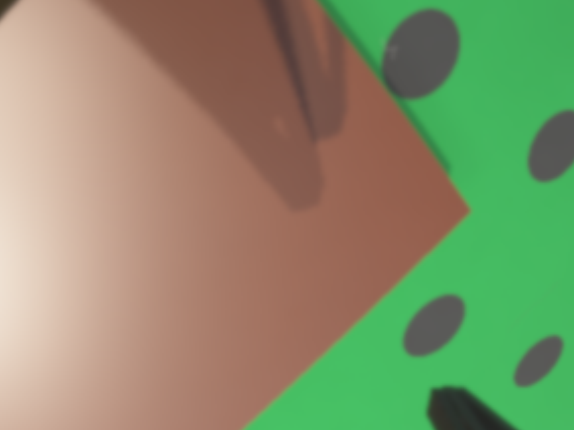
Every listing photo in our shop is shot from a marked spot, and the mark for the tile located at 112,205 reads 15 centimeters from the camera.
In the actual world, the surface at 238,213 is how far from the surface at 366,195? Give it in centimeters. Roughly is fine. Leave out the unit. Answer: 3
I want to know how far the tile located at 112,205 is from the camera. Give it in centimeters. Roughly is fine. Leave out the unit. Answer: 15
